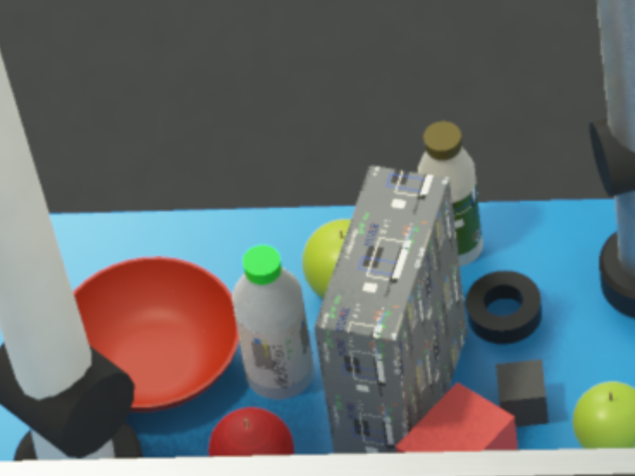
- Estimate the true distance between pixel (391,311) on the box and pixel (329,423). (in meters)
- Around 0.14 m.
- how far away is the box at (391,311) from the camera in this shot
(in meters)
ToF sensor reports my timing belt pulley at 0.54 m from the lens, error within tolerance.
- Around 3.78 m.
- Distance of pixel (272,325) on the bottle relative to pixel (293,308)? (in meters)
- Around 0.02 m.
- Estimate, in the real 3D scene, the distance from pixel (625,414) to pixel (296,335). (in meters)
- Around 0.27 m.
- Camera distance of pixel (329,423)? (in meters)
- Around 3.88 m.
